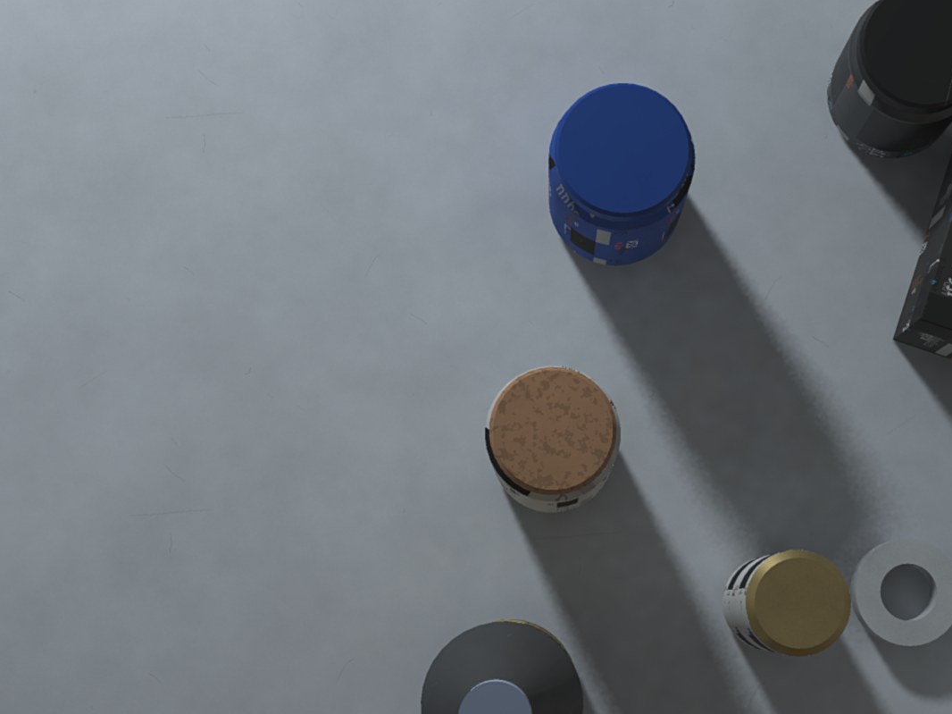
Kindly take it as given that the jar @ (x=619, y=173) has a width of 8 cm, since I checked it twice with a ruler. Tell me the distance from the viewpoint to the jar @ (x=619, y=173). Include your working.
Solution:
Physical span = 8.0 cm (your figure)
Edges: (548, 174), (693, 174)
Span in pixels = 693 - 548 = 145 px
Focal length ≈ 1860 px
Depth = focal length * physical span / span in pixels = 1860 * 8.0 / 145 = 102.6 cm
